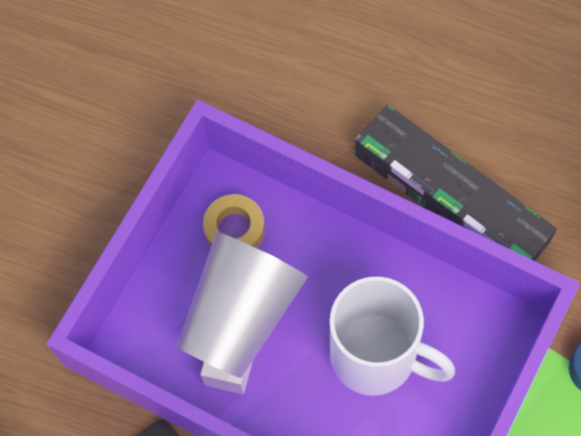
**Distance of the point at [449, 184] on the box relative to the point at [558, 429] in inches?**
10 inches

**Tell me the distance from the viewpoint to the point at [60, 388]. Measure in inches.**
45 inches

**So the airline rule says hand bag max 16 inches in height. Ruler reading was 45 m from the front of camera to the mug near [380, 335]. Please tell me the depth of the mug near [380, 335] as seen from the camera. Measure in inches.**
Roughly 45 inches. The 45 m figure must have the wrong number or unit.

